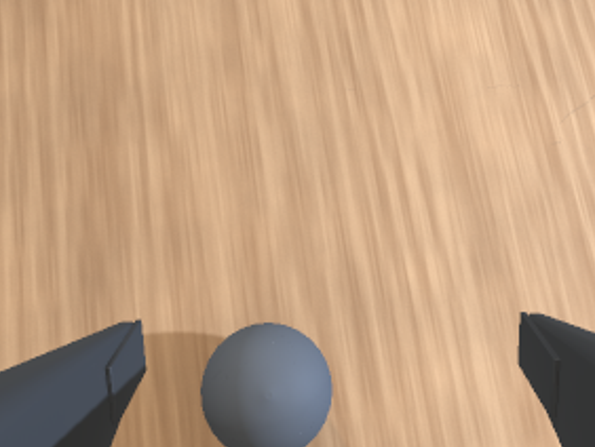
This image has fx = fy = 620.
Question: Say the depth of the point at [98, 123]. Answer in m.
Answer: ~0.293 meters

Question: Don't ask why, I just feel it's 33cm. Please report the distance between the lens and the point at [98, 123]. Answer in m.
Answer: ~0.293 meters

